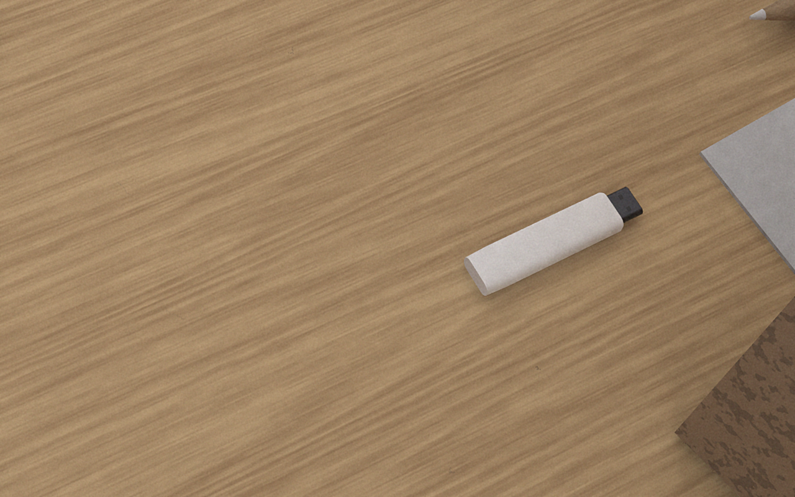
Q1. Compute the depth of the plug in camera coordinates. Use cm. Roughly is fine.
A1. 39 cm

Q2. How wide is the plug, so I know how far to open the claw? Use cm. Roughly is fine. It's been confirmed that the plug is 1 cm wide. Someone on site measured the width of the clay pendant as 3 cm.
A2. 1 cm

